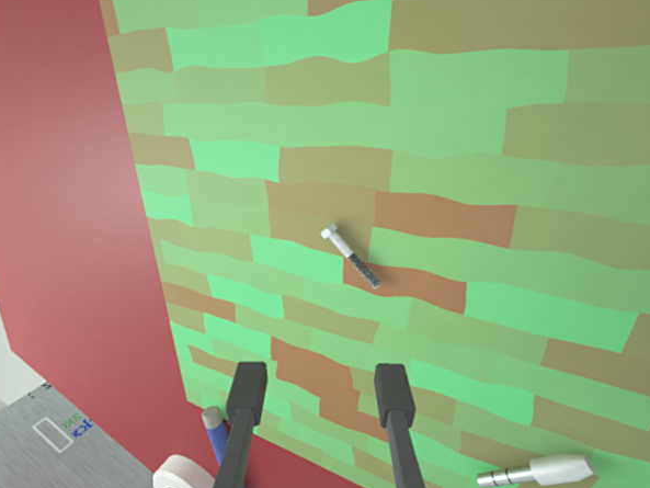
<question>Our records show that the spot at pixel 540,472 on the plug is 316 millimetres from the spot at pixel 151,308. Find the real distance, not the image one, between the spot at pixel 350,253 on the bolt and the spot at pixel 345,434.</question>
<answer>156 millimetres</answer>
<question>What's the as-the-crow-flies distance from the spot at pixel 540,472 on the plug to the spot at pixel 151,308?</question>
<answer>316 millimetres</answer>
